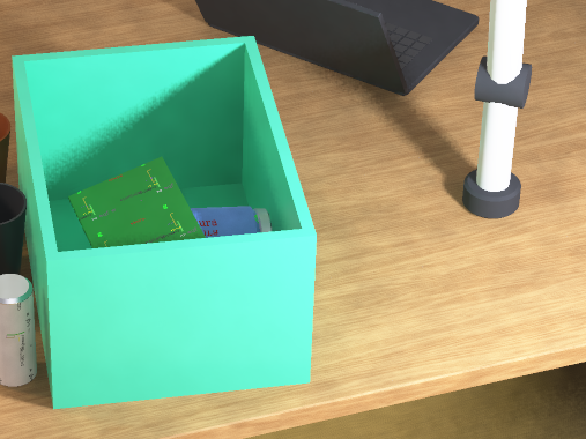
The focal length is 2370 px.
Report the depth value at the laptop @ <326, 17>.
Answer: Maybe 312 cm.
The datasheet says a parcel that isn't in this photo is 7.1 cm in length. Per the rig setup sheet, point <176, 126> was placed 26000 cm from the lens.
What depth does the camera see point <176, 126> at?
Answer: About 298 cm, going by the photo. Is 26000 cm a typo?
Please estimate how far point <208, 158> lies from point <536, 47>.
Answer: Estimated: 56 cm.
